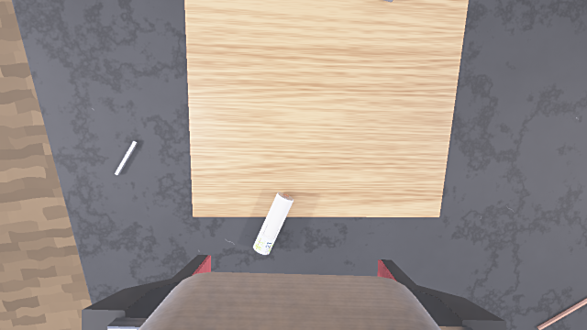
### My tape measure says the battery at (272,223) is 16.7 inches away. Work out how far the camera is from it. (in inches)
16.7 inches

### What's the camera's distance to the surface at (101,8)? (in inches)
Approx. 14.9 inches

